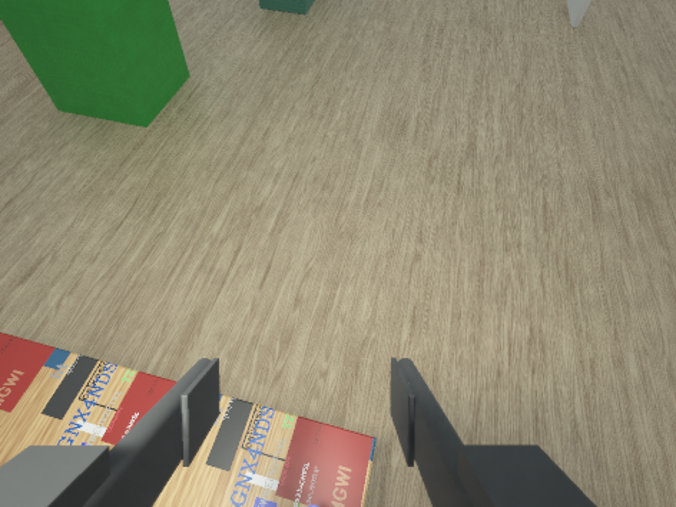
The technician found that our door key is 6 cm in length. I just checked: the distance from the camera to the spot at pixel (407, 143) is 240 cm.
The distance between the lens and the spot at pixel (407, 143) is 240 cm.
